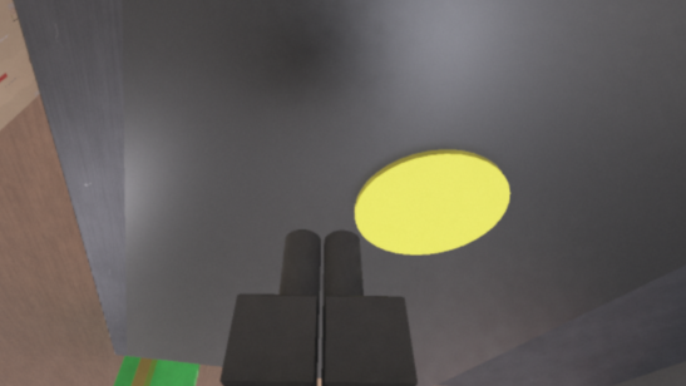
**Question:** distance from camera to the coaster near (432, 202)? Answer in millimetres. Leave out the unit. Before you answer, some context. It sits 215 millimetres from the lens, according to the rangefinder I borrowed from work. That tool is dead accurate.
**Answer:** 215

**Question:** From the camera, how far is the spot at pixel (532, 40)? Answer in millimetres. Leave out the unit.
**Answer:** 149

